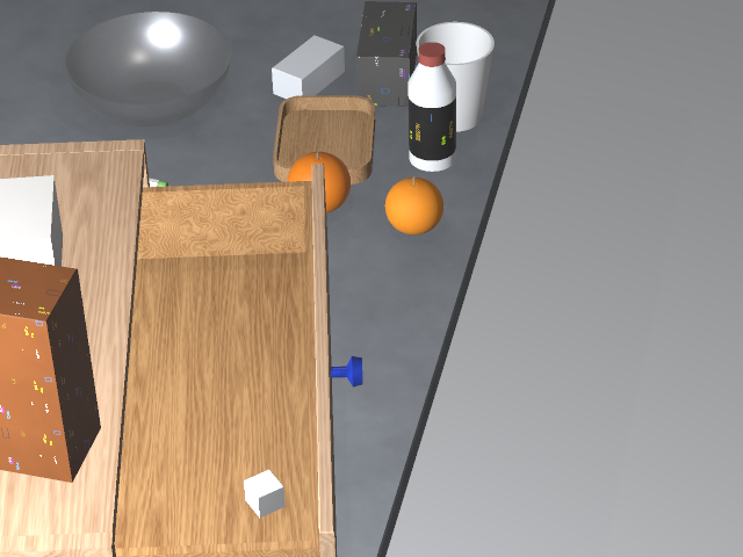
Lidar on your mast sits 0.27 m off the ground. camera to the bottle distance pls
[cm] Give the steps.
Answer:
True size ≈ 5.2 cm
Opposite edges: (409, 106), (455, 106)
Size in the image = 455 - 409 = 46 px
Focal length ≈ 2130 px
Depth = focal length × true size / size in the image = 2130 × 5.2 / 46 = 240.8 cm
